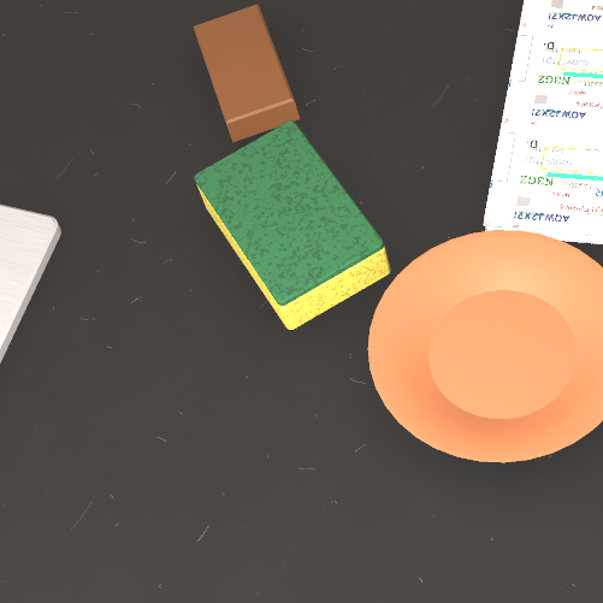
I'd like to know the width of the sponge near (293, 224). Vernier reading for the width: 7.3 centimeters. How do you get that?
Real size ≈ 7.3 cm (as stated)
There's nothing to calculate: the width is 7.3 cm.
